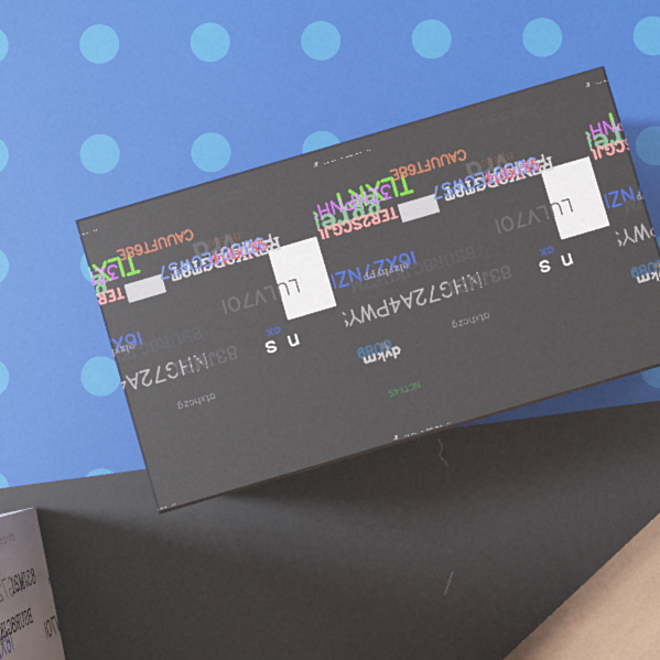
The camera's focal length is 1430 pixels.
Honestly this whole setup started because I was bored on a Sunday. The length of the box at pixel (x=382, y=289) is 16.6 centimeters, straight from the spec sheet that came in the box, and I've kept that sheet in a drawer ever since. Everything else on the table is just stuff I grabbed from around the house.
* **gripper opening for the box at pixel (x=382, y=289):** 9.1 centimeters
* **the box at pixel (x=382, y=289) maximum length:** 16.6 centimeters
